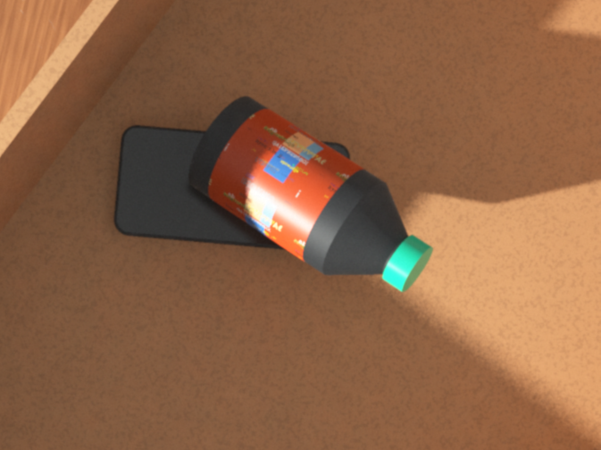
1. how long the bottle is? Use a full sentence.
The overall length of the bottle works out to 14 cm.
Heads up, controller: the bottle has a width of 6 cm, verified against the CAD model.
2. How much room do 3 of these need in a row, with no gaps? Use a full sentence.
That comes to 18 cm.
